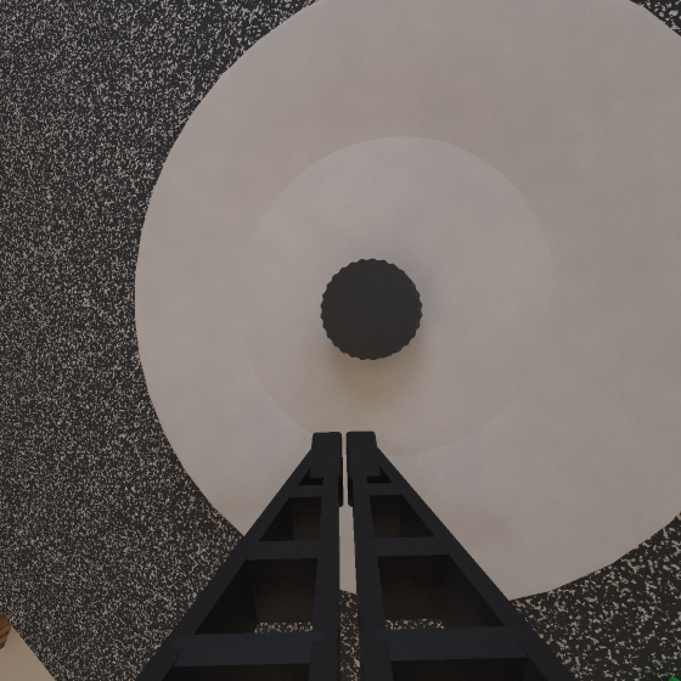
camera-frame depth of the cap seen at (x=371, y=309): 14.5cm
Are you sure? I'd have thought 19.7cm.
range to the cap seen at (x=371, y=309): 14.5cm
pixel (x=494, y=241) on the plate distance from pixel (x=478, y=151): 3.9cm
